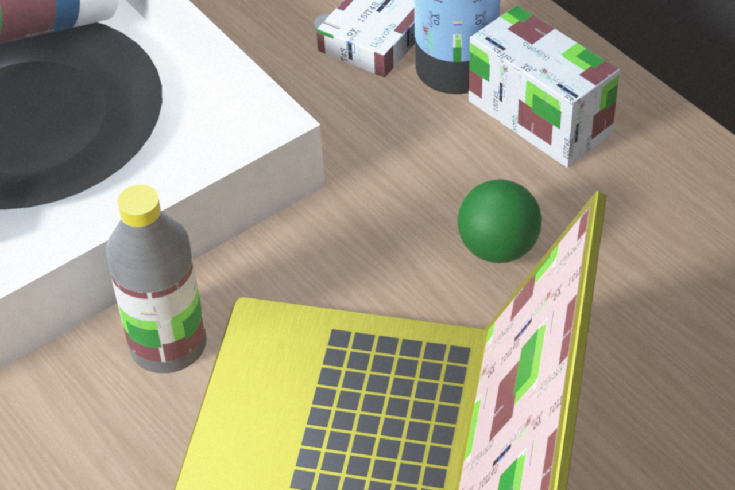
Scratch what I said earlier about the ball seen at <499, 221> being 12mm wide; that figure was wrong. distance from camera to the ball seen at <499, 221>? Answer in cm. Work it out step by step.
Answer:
Real span ≈ 6.7 cm
Opposite edges: (457, 221), (541, 221)
Span in the image = 541 - 457 = 84 px
Focal length ≈ 1610 px
Distance from the camera = focal length * real span / span in the image = 1610 * 6.7 / 84 = 128.4 cm
